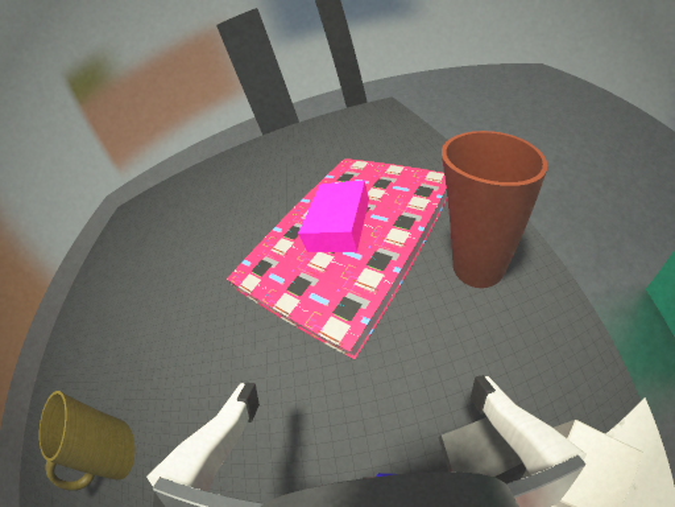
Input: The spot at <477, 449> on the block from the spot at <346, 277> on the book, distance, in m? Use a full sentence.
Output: A string stretched from the spot at <477, 449> on the block to the spot at <346, 277> on the book would measure 0.159 m.
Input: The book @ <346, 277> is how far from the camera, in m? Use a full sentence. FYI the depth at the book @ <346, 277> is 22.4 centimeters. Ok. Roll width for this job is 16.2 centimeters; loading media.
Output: Seen from the camera, the book @ <346, 277> lies at a depth of 0.224 m.
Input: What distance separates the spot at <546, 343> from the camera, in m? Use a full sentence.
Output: The range from the camera to the spot at <546, 343> is 0.154 m.
